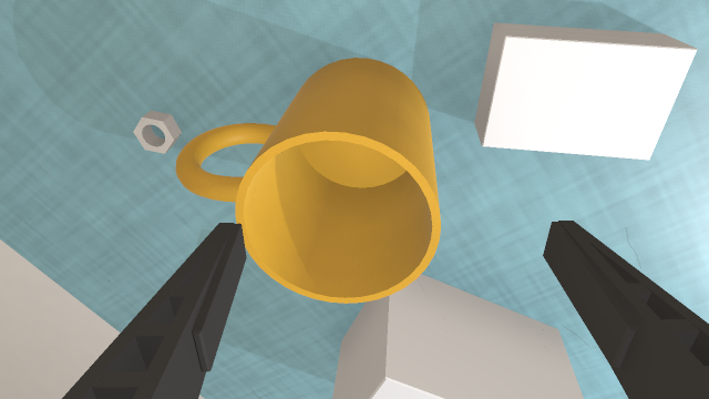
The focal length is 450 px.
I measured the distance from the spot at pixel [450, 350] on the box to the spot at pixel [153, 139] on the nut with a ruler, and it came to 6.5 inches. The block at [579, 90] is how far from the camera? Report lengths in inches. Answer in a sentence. The depth is 6.2 inches.
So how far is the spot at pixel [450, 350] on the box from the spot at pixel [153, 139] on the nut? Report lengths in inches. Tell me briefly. 6.5 inches, going by the figure you gave.
